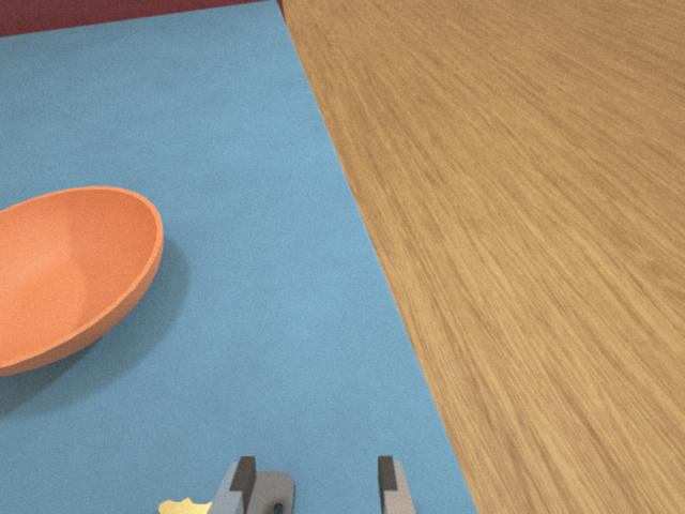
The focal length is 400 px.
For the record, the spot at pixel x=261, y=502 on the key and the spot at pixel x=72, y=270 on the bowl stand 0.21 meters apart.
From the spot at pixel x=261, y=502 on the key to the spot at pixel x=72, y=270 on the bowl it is 0.21 meters.
